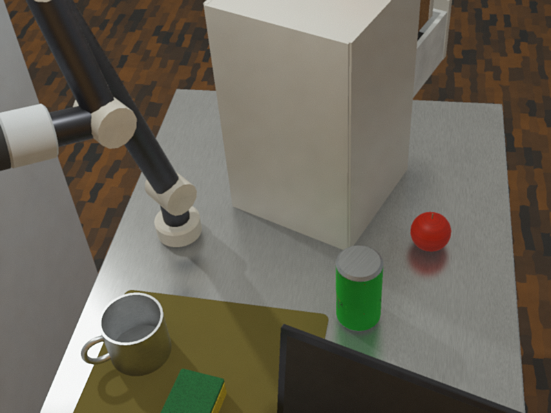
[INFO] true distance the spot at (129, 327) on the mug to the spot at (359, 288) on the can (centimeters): 35.4
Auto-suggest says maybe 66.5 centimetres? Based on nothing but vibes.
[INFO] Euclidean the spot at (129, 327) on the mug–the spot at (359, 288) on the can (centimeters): 35.4
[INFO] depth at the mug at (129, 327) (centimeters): 114.9
